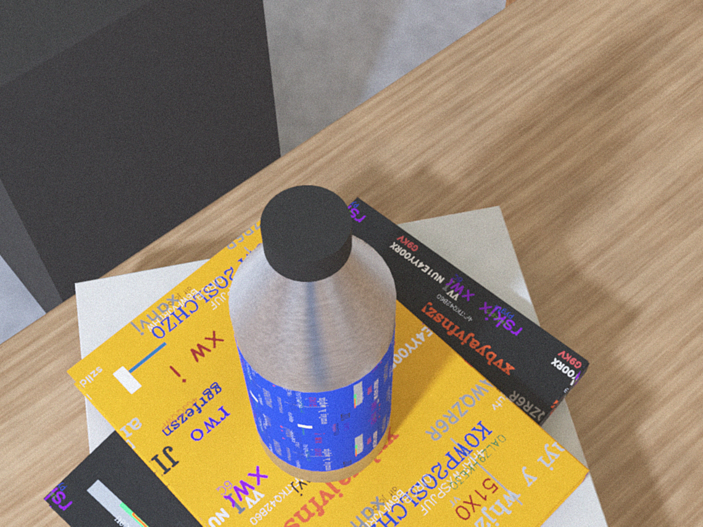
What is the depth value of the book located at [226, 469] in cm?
47.6 cm
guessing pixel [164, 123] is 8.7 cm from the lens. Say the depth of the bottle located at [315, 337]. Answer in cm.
36.5 cm
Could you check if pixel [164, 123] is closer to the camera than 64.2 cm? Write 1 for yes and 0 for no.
0
